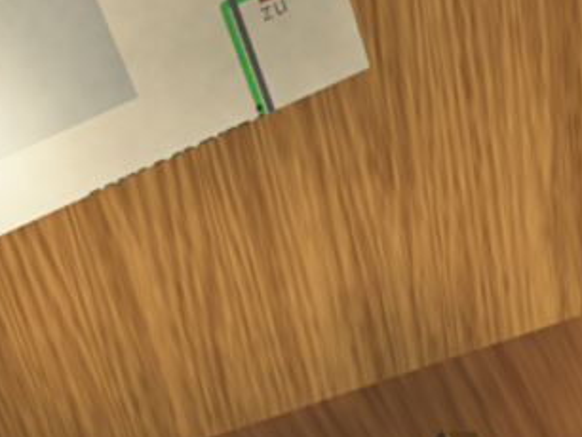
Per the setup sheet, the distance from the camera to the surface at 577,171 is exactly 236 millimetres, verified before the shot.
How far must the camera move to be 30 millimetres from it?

206 millimetres

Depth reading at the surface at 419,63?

214 millimetres

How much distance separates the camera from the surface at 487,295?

235 millimetres

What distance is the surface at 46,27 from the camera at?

155 millimetres

